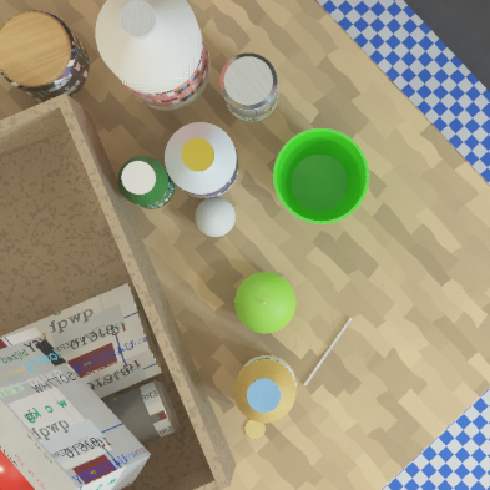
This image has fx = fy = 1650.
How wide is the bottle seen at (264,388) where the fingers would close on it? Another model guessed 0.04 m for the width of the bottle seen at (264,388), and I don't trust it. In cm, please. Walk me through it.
Distance ≈ 150.8 cm
Edge pixels: (233, 388), (294, 388)
Apparent size = 294 - 233 = 61 px
True size = distance × apparent size / focal length = 150.8 × 61 / 1650 = 5.6 cm
